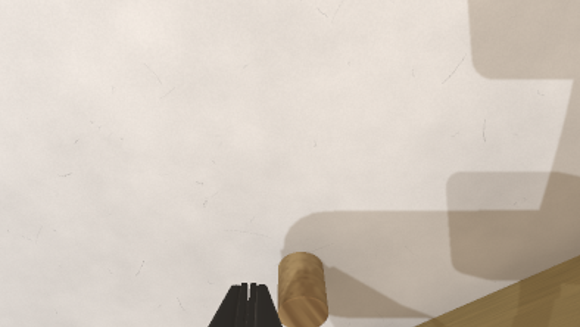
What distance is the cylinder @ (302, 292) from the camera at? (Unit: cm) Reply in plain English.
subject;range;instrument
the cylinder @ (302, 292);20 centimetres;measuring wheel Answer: That's 20 centimetres.
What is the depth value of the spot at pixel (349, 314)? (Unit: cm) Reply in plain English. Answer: Depth: 25.1 centimetres.
